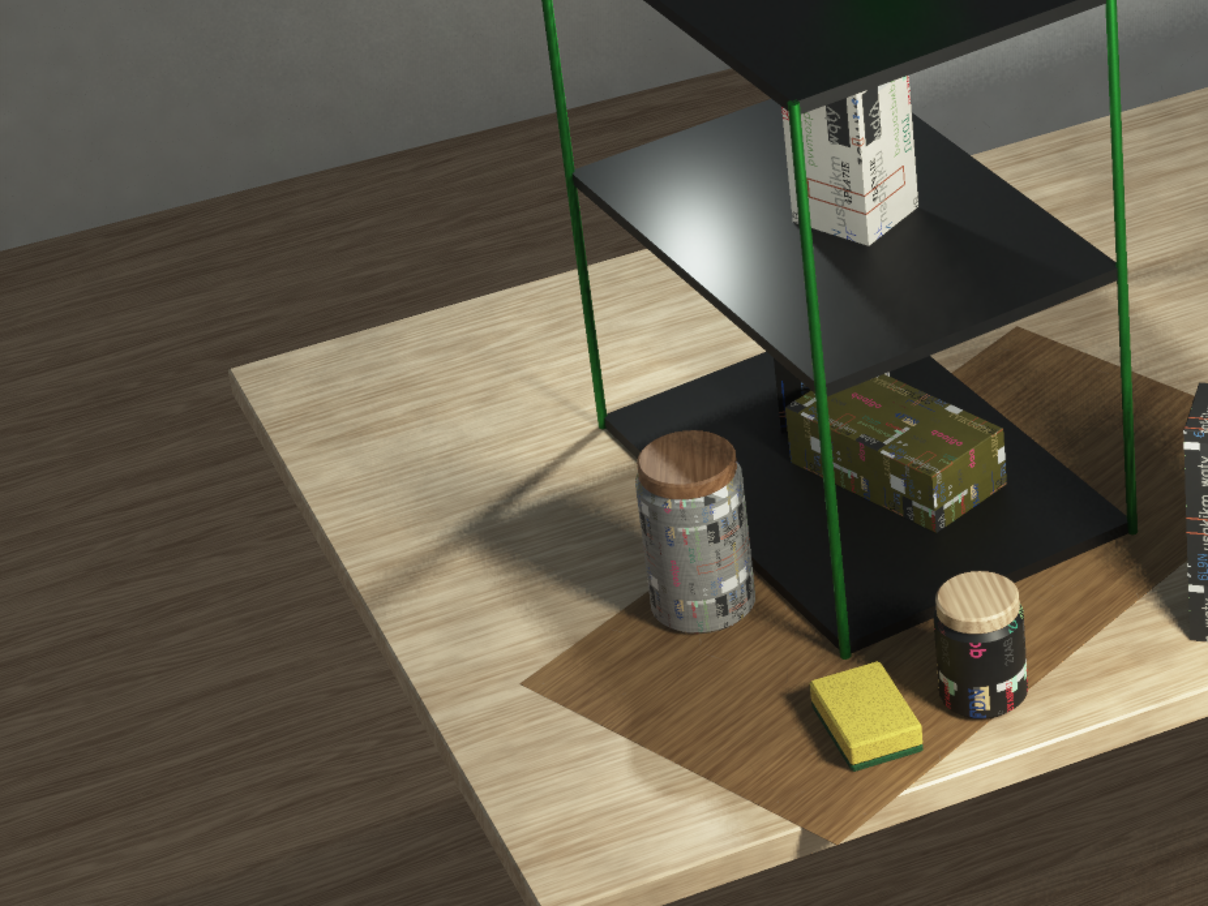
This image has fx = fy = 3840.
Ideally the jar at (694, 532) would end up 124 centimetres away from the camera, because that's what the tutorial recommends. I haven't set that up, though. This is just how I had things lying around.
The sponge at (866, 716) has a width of 7 centimetres.
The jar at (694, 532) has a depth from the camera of 299 centimetres.
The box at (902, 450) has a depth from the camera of 313 centimetres.
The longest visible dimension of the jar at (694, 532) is 16 centimetres.
